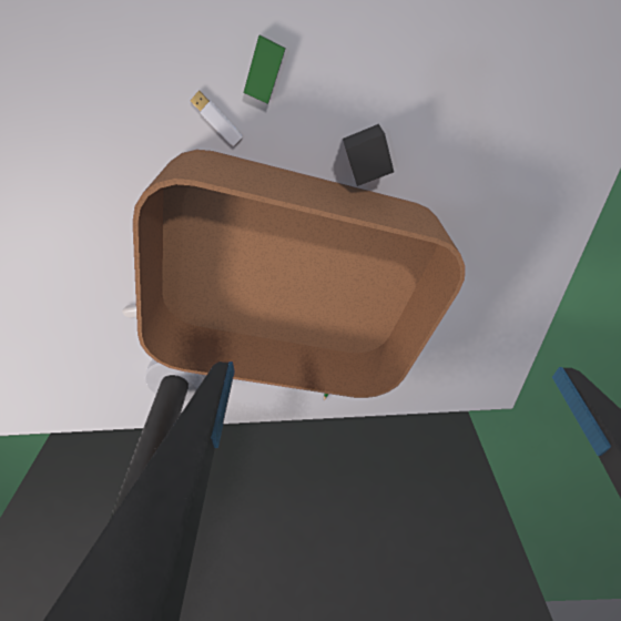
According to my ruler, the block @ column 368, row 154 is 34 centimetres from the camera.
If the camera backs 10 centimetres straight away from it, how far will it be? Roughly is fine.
44 centimetres
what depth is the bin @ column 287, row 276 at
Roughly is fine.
~46 centimetres
